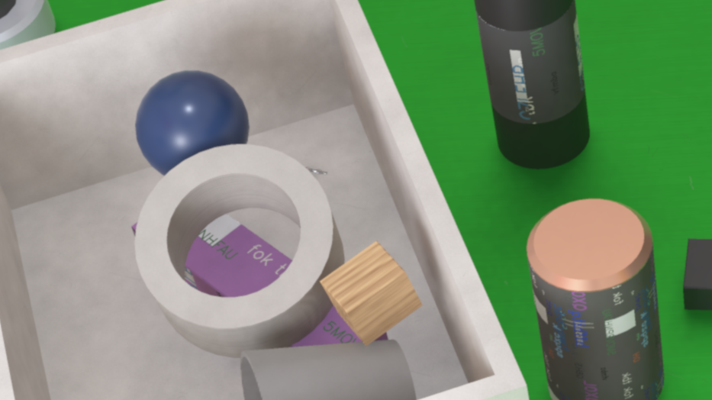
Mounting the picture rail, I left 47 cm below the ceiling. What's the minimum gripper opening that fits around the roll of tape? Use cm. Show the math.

Distance ≈ 107.8 cm
Edge pixels: (145, 282), (334, 219)
Size in the image = sqrt((334 - 145)^2 + (282 - 219)^2) = 199 px
Focal length ≈ 1940 px
True size = distance * size in the image / focal length = 107.8 * 199 / 1940 = 11.1 cm
